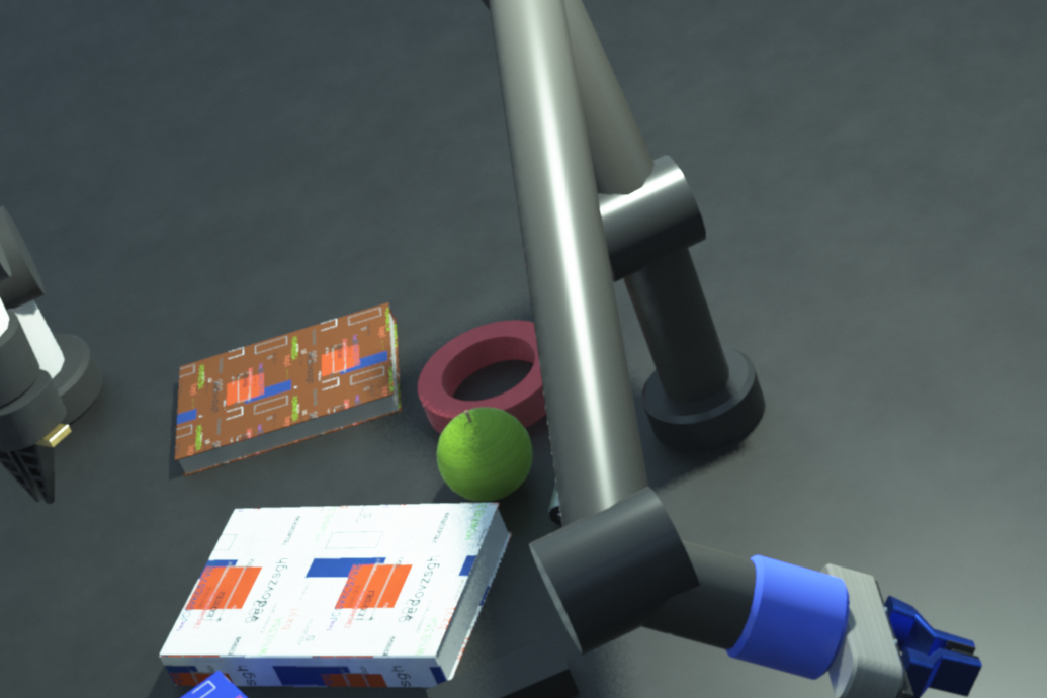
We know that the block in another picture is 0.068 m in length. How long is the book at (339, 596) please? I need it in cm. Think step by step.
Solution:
Depth ≈ 182.8 cm
Opposite edges: (190, 594), (486, 594)
Size in pixels = 486 − 190 = 296 px
Focal length ≈ 2560 px
Real size = depth × size in pixels / focal length = 182.8 × 296 / 2560 = 21.1 cm
